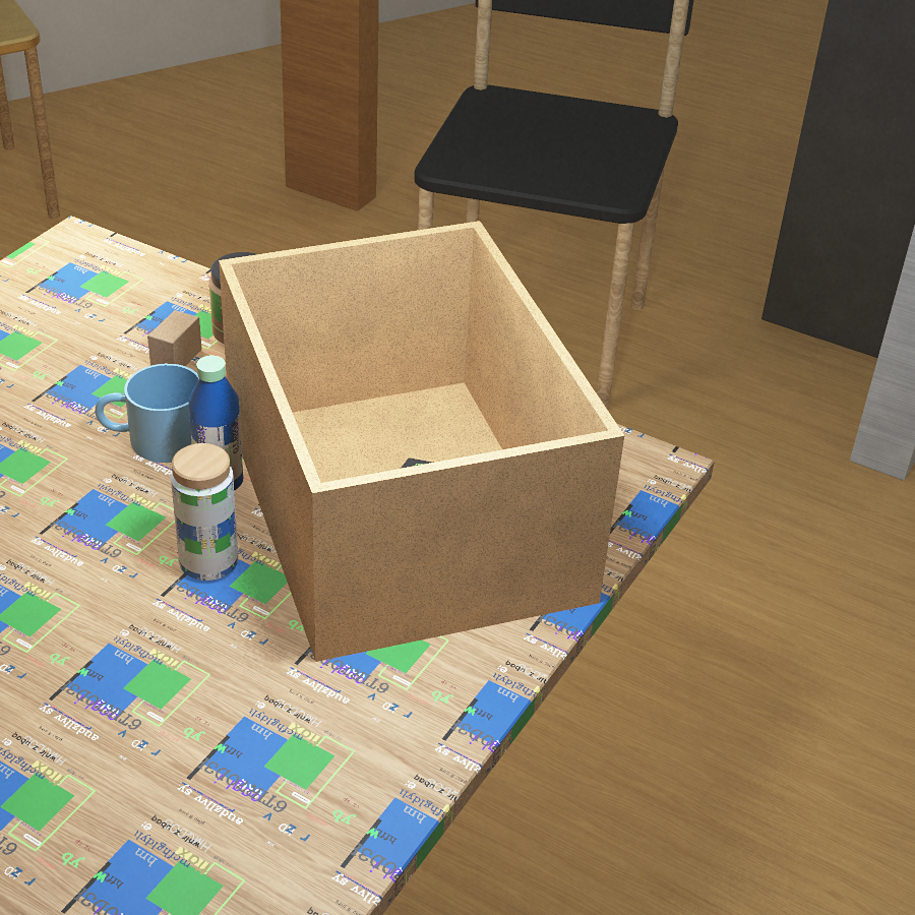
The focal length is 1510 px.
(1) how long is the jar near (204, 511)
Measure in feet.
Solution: Around 0.5 feet.
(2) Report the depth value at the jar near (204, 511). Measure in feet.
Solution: Around 4.9 feet.
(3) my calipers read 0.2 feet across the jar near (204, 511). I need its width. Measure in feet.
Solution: 0.2 feet.
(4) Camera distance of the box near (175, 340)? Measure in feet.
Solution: Around 6.1 feet.
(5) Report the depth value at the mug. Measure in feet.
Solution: Around 5.6 feet.
